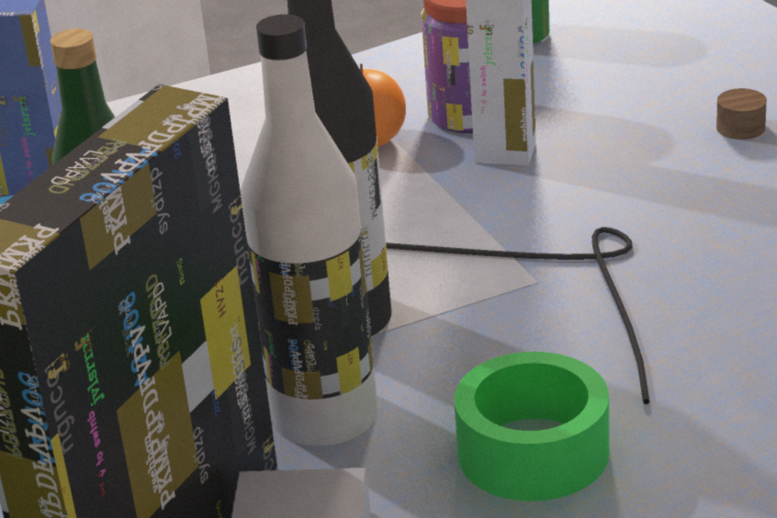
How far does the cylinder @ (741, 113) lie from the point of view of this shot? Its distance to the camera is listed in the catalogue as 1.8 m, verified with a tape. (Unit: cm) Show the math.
Distance = 180.0 cm (as stated)
No estimate is needed, so the answer is 180.0 cm.
